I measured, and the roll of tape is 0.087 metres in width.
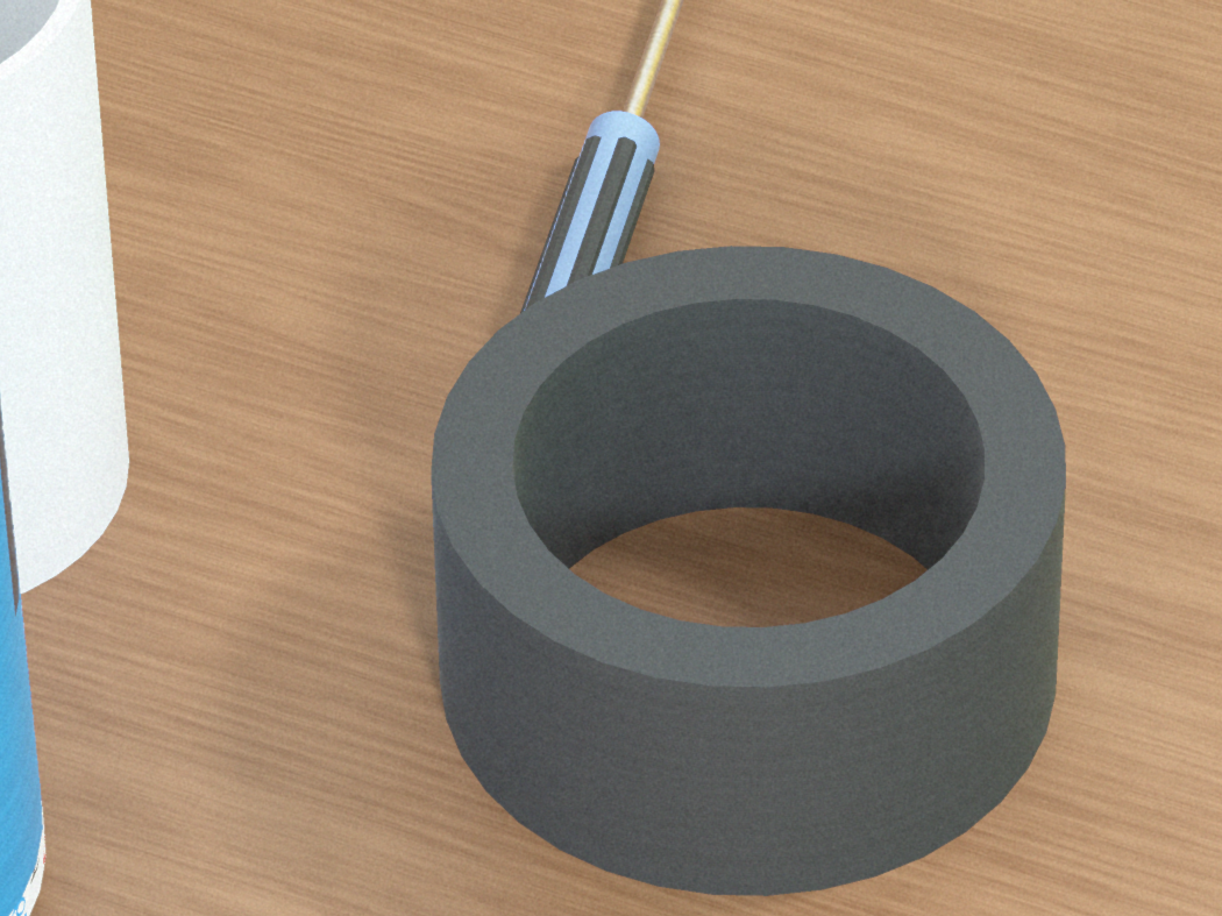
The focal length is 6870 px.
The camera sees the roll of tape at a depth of 0.932 metres.
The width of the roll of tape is 0.087 metres.
